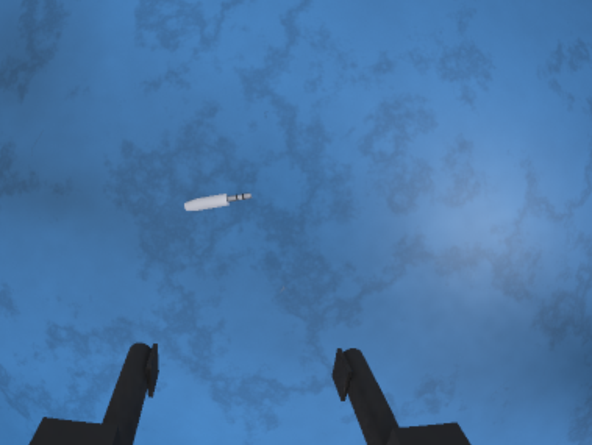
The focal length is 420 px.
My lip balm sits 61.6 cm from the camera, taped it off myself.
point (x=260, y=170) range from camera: 23.6 cm
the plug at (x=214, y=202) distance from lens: 23.1 cm
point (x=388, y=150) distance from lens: 23.5 cm
